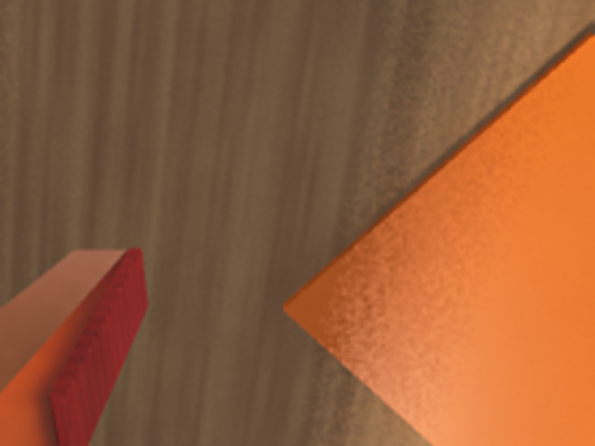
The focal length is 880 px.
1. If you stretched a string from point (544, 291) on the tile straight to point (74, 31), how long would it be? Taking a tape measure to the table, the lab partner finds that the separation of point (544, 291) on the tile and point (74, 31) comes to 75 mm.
75 mm
